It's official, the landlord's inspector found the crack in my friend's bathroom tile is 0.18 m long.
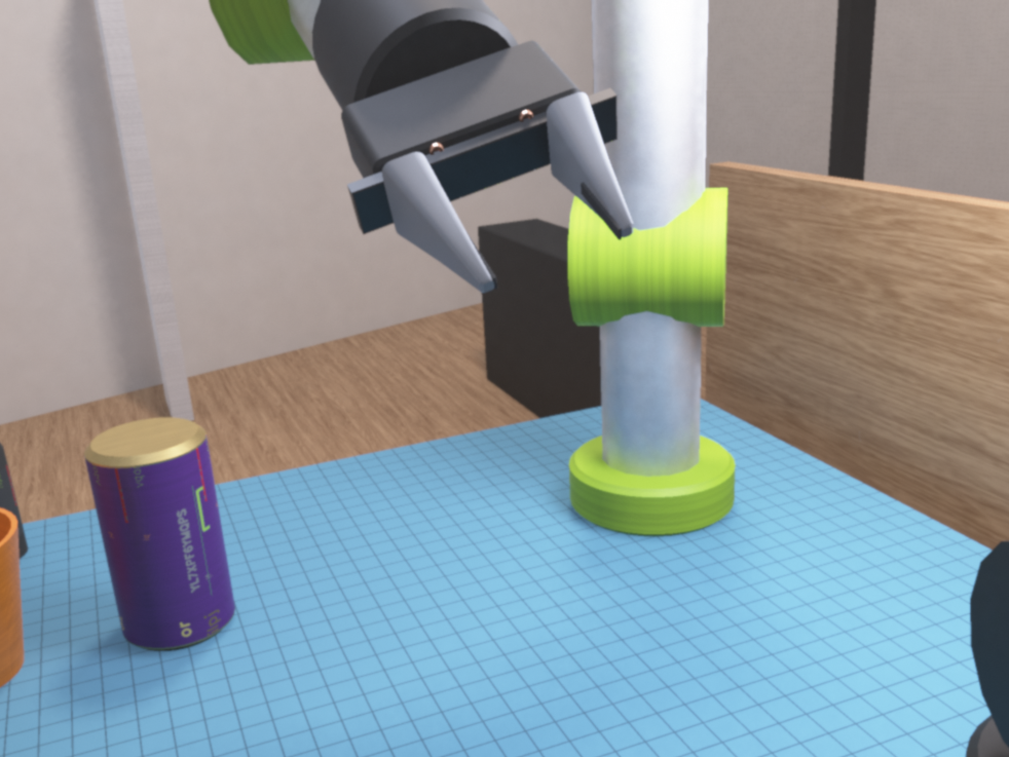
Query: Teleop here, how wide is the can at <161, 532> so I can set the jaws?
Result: 0.063 m
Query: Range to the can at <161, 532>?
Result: It's about 0.549 m away.
